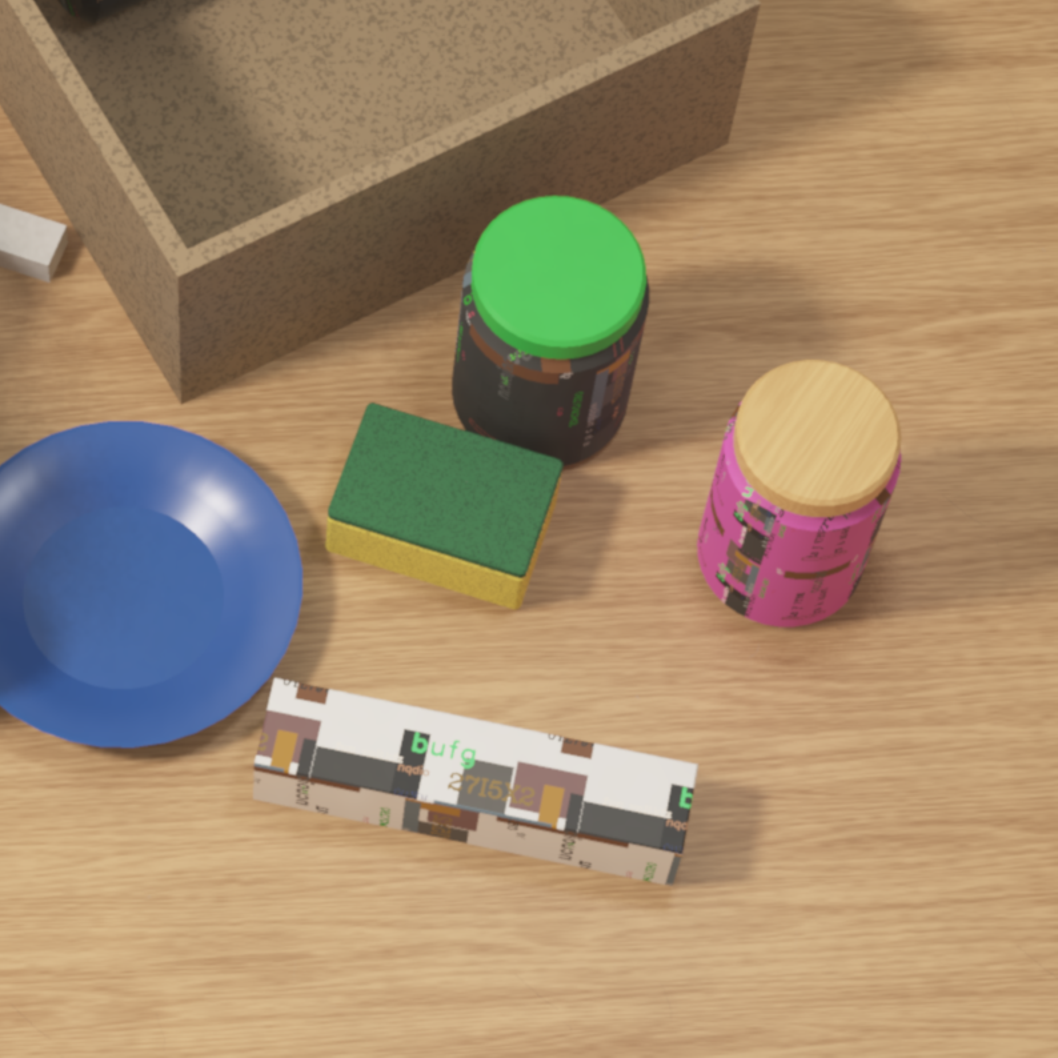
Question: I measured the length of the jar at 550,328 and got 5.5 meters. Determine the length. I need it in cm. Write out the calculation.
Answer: 5.5 meters can't be right, so I'll go by the picture.
Distance ≈ 160.4 cm
Edge pixels: (523, 447), (575, 199)
Size in the image = √((575 - 523)² + (447 - 199)²) = 253 px
Focal length ≈ 3580 px
Real size = distance × size in the image / focal length = 160.4 × 253 / 3580 = 11.3 cm
